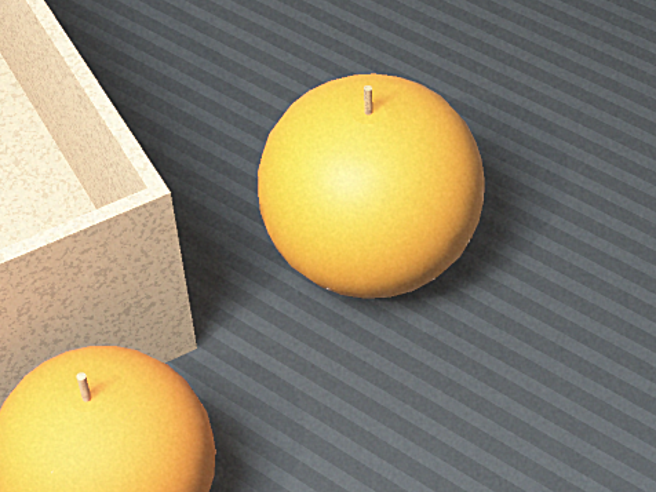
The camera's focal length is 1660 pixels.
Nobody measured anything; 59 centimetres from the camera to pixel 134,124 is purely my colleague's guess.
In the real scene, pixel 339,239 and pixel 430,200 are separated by 3 centimetres, point to point.
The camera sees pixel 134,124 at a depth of 60 centimetres.
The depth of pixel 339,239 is 50 centimetres.
